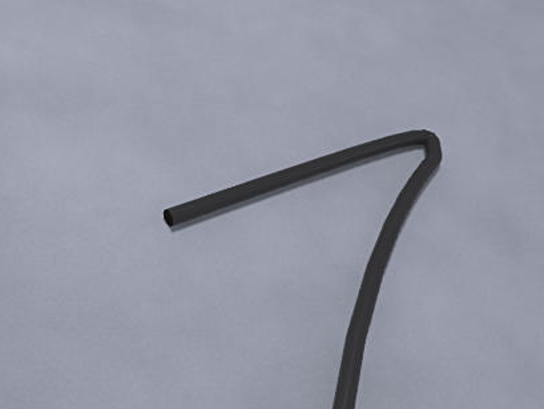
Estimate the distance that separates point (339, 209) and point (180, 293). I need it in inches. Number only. 2.4
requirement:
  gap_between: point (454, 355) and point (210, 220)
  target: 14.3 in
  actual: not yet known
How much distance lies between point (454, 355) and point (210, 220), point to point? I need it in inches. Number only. 3
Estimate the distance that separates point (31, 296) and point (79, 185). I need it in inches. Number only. 1.5
